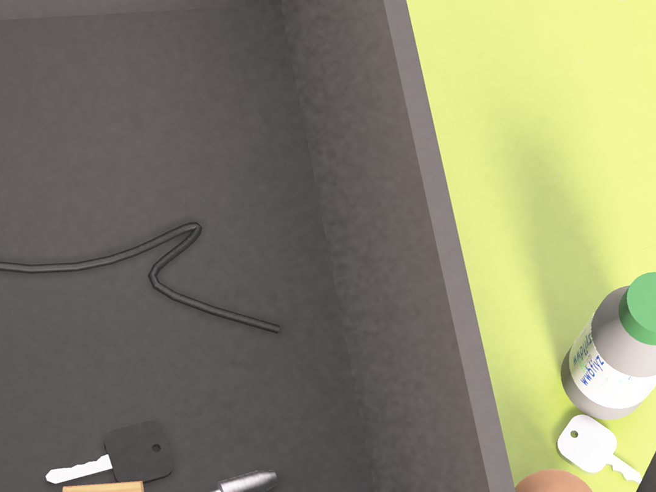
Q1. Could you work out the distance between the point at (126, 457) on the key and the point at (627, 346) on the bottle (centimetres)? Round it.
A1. 23cm

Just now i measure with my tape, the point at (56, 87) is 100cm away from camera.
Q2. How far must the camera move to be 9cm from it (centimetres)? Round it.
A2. 91cm

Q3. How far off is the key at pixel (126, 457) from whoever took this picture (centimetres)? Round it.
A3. 92cm

